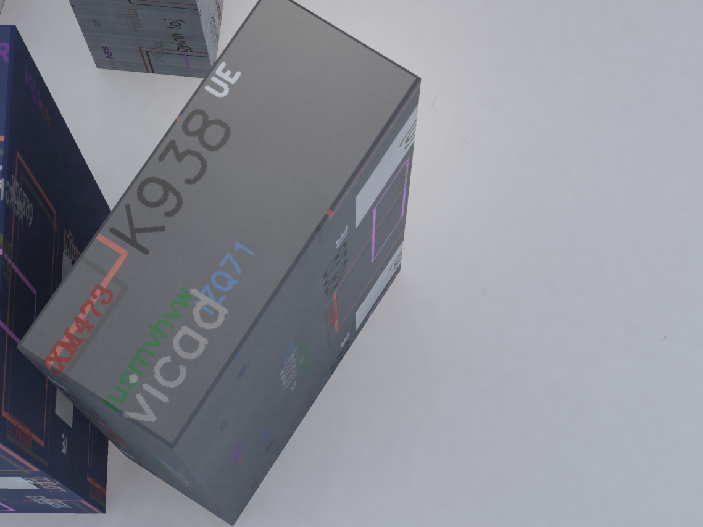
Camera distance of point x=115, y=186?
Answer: 54.3 centimetres
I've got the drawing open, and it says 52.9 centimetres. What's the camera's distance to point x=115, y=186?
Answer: 52.9 centimetres
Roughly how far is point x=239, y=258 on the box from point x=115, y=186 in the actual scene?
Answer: 19 centimetres
